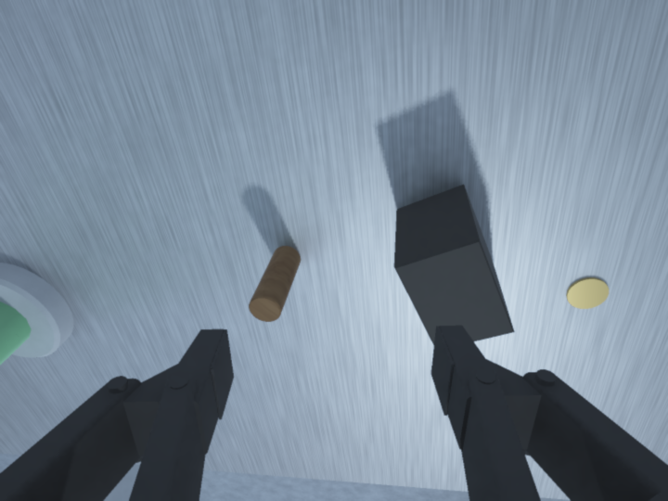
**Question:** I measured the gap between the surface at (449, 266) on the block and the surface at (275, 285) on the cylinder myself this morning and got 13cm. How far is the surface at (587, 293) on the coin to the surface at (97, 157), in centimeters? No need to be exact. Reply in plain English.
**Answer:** The 3D distance between the surface at (587, 293) on the coin and the surface at (97, 157) comes to 41cm.

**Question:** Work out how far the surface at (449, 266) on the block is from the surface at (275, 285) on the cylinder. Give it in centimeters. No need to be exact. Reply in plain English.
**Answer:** As the crow flies, the surface at (449, 266) on the block to the surface at (275, 285) on the cylinder is 13cm.

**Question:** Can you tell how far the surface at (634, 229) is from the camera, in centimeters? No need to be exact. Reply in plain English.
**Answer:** The camera is separated from the surface at (634, 229) by 31cm.

